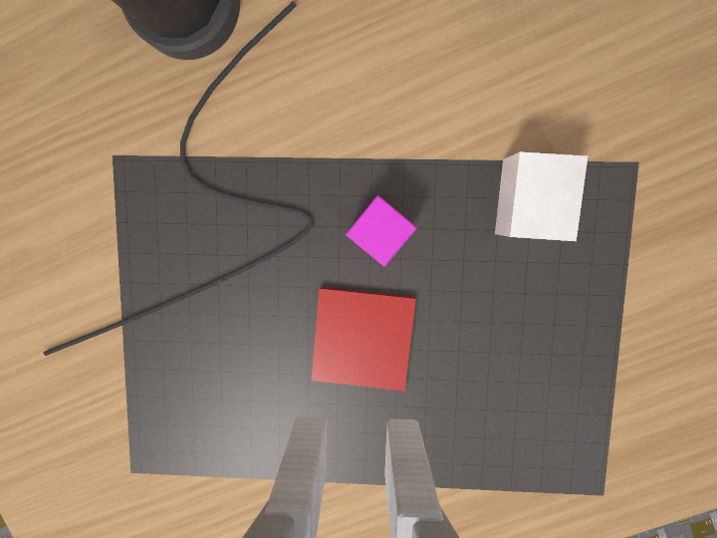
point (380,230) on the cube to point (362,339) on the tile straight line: 0.101 m.
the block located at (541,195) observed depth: 0.301 m.
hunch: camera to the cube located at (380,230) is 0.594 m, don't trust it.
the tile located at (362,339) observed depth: 0.356 m.
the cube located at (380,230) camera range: 0.311 m.
